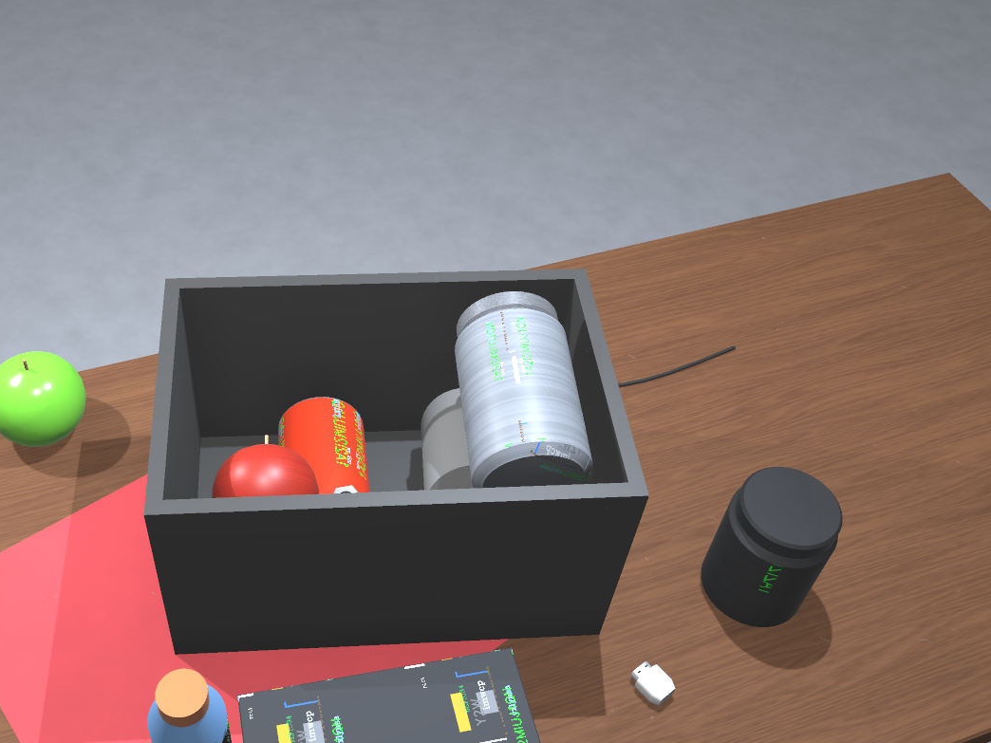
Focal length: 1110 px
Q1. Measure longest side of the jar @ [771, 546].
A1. 118 millimeters

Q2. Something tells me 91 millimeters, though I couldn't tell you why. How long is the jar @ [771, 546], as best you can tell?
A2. 118 millimeters

